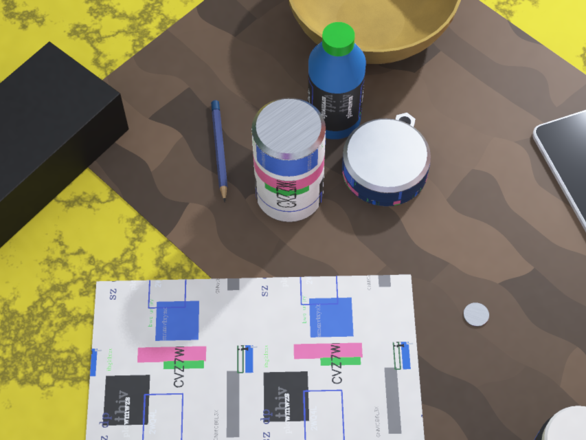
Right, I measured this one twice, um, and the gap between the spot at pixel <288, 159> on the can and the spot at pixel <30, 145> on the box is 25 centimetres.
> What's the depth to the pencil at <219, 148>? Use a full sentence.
In camera coordinates, the pencil at <219, 148> has a depth of 109.6 centimetres.
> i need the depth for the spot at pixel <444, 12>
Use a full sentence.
Along the camera's viewing axis, the spot at pixel <444, 12> is 114.8 centimetres out.
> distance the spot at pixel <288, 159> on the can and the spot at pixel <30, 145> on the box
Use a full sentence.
In the real scene, the spot at pixel <288, 159> on the can and the spot at pixel <30, 145> on the box are separated by 25 centimetres, point to point.
